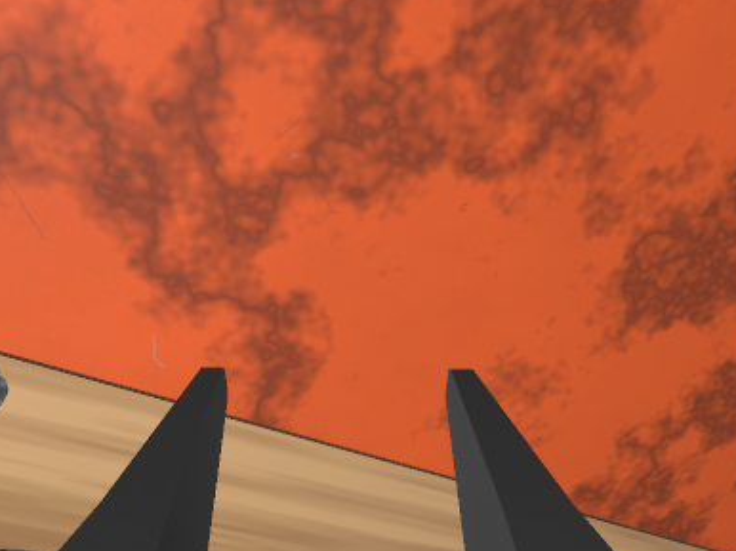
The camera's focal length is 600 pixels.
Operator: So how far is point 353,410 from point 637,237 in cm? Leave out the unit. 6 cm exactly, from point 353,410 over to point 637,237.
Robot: 6
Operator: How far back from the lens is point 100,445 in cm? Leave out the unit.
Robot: 10
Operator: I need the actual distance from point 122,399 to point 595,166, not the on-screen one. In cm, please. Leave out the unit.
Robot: 8.7
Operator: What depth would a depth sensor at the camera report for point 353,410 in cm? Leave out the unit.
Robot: 11.2
